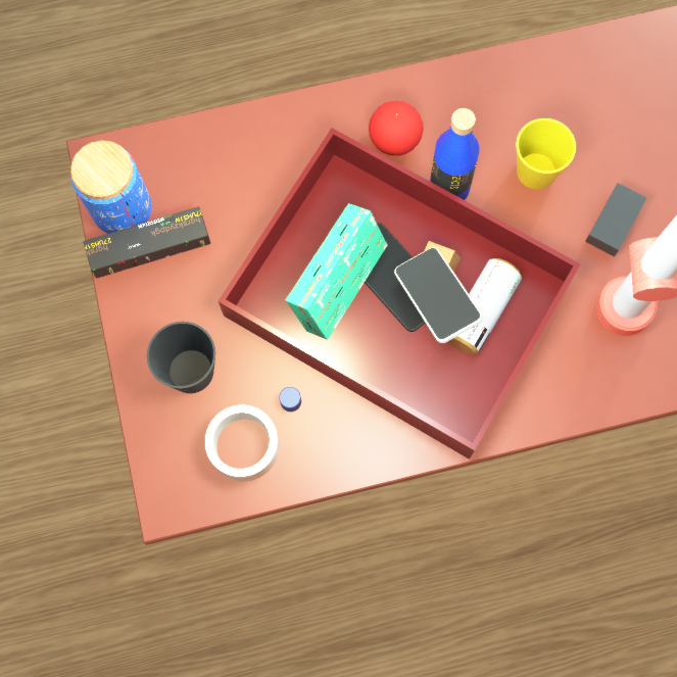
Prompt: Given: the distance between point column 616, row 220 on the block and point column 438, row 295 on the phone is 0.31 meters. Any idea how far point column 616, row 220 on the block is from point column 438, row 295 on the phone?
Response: 0.31 meters

